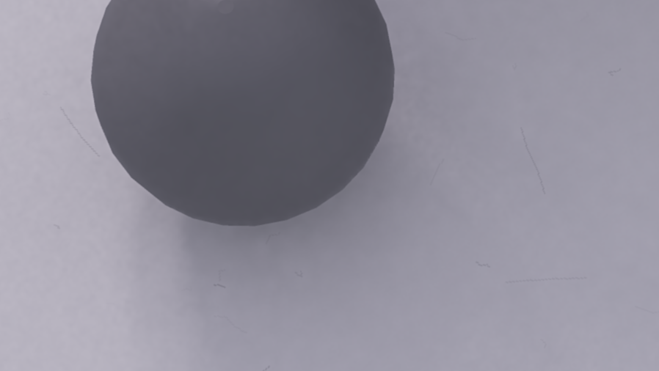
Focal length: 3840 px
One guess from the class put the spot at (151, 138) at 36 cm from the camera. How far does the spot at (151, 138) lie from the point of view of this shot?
70 cm

